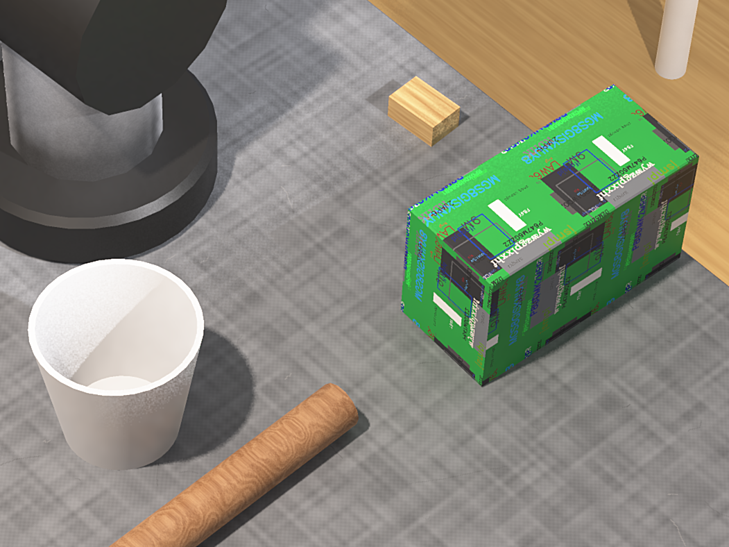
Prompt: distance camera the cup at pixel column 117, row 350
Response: 1.37 meters

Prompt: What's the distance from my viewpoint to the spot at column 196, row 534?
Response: 1.31 meters

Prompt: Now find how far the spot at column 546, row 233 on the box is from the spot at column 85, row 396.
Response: 0.24 meters

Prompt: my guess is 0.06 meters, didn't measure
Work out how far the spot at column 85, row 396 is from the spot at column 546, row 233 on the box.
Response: 0.24 meters

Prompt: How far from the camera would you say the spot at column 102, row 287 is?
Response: 1.34 meters

